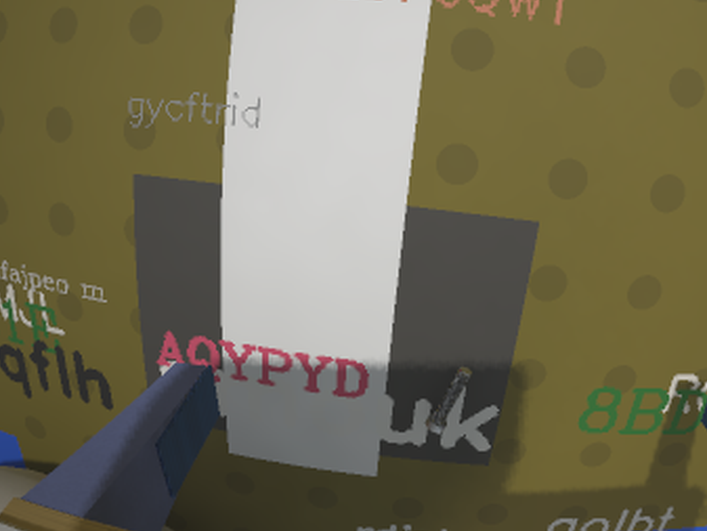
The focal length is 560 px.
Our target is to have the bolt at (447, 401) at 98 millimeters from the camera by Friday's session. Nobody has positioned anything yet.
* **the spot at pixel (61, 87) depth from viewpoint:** 110 millimeters
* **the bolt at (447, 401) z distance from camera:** 119 millimeters
